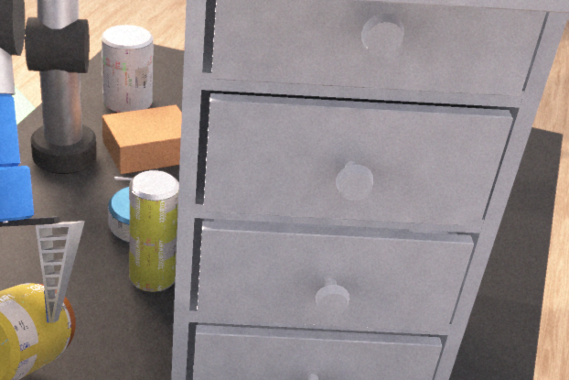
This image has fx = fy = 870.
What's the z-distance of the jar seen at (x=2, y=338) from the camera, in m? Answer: 0.718 m
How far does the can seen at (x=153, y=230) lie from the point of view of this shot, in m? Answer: 0.917 m
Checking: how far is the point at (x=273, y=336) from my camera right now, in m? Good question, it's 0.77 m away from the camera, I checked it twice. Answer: 0.77 m
